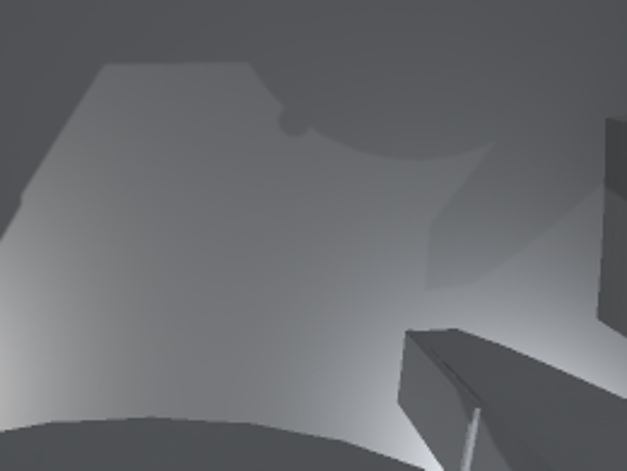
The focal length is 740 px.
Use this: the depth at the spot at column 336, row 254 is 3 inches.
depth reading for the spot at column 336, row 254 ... 3 inches
